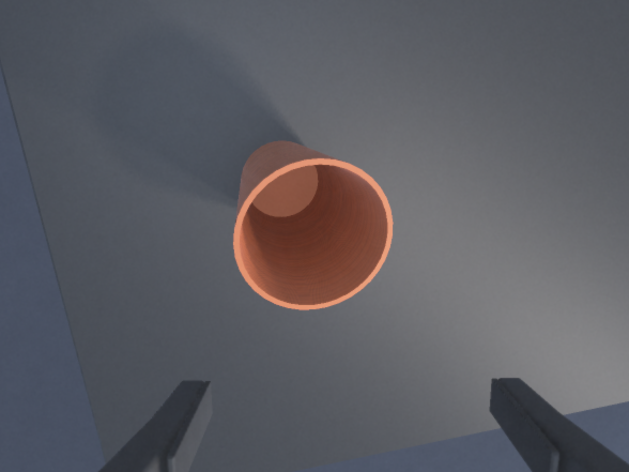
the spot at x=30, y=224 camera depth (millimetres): 1138
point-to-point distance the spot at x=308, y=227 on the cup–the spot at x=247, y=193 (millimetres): 102
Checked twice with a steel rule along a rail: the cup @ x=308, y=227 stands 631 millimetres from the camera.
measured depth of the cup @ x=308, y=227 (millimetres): 631
